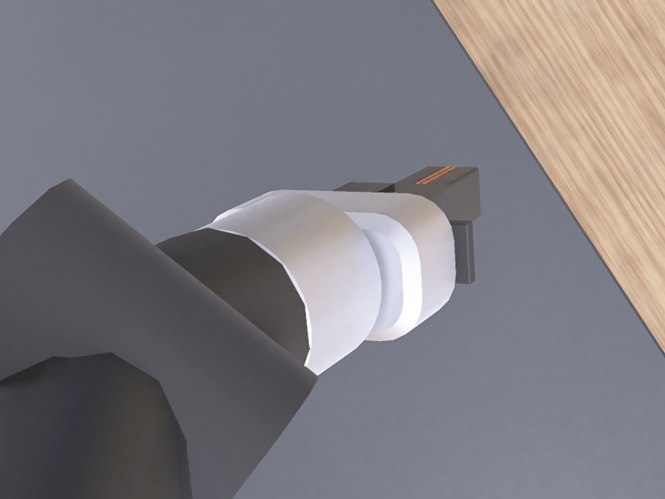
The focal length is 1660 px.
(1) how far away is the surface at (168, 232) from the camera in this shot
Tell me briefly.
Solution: That's 1022 millimetres.
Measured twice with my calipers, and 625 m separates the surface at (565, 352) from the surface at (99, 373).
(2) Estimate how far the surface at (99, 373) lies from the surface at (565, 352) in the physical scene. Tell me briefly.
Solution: It looks closer to 625 millimetres, so I'd double-check that 625 m.
